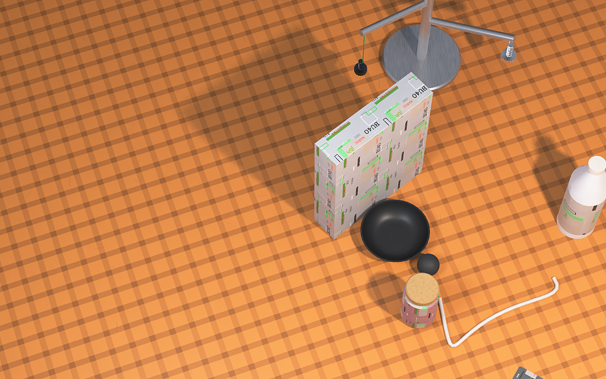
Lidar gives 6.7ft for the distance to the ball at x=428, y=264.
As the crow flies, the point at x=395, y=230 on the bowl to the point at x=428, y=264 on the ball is 0.3ft.
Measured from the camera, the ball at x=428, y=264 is 6.7ft away.
